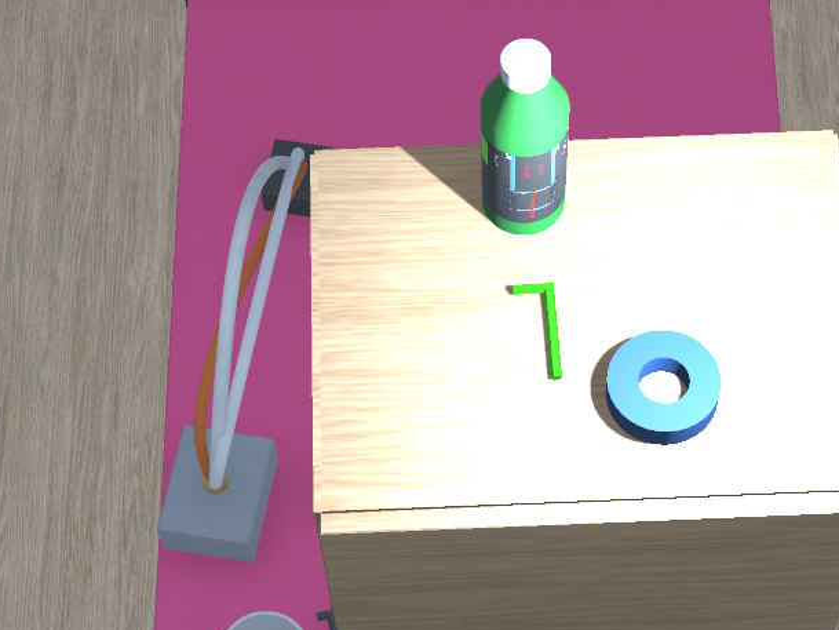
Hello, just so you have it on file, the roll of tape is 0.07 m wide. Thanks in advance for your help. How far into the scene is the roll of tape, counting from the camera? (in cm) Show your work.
Real size ≈ 7.0 cm (your figure)
Edge pixels: (606, 387), (719, 387)
Apparent size = 719 − 606 = 113 px
Focal length ≈ 2180 px
Depth = focal length × real size / apparent size = 2180 × 7.0 / 113 = 135.0 cm
